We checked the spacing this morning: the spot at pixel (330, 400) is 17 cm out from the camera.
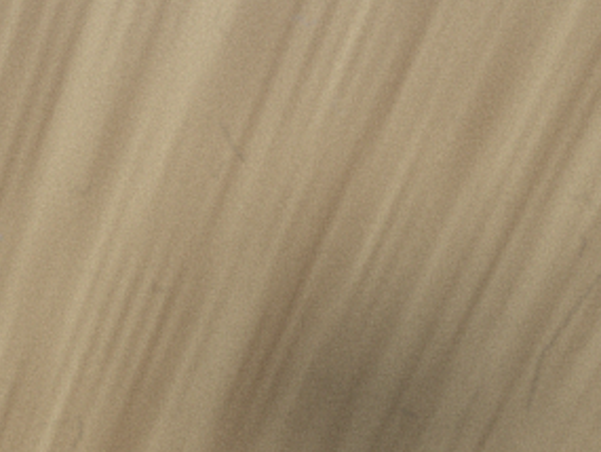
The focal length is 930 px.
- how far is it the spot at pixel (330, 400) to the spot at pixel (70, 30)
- I get 7.8 cm.
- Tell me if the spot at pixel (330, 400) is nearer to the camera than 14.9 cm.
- no
